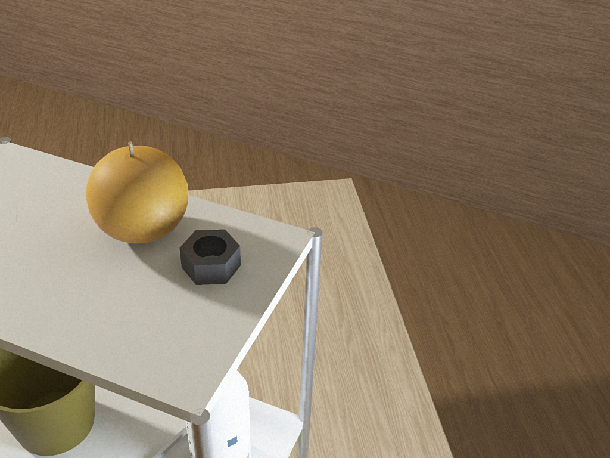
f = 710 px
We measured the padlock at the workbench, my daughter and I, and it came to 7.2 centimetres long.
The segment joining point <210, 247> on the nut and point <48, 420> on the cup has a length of 20.5 centimetres.
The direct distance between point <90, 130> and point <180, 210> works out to 289.1 centimetres.
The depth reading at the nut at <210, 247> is 45.1 centimetres.
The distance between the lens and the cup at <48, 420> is 53.4 centimetres.
